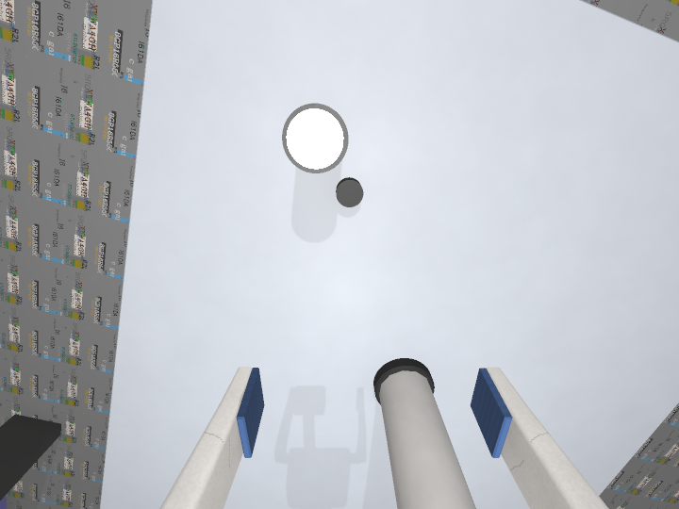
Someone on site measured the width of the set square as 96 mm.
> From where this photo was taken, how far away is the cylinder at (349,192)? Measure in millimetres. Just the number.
382
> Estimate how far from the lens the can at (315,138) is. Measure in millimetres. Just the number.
257
